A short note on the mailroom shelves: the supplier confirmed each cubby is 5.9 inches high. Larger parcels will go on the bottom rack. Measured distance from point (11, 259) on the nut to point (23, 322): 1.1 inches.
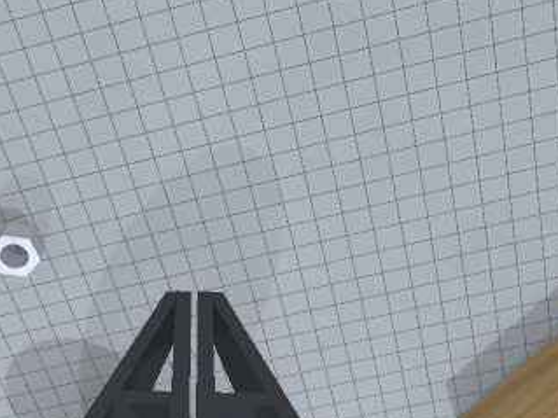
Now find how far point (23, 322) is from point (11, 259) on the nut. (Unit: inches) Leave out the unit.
1.1

